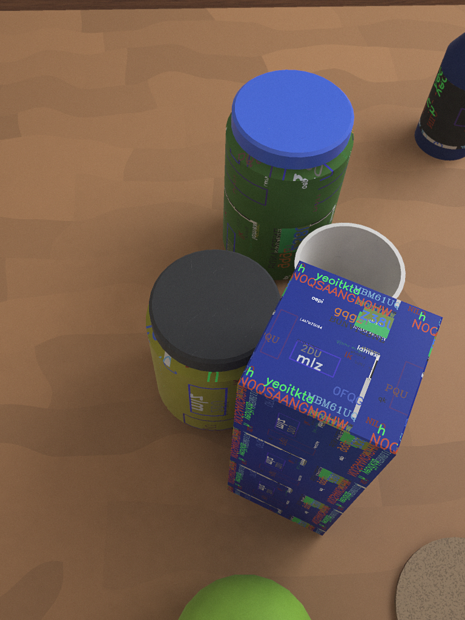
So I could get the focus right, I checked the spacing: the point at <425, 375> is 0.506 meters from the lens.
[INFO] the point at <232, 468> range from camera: 0.399 meters
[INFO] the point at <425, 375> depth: 0.506 meters
